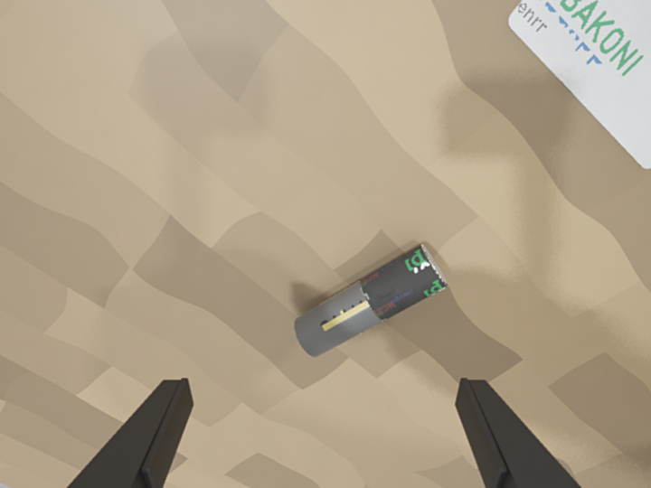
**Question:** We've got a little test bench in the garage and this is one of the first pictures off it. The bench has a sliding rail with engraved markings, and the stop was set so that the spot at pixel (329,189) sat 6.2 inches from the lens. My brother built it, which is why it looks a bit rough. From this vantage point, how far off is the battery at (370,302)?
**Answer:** 6.3 inches

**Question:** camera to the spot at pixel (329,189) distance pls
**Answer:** 6.2 inches

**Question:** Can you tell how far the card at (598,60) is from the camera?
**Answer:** 5.2 inches

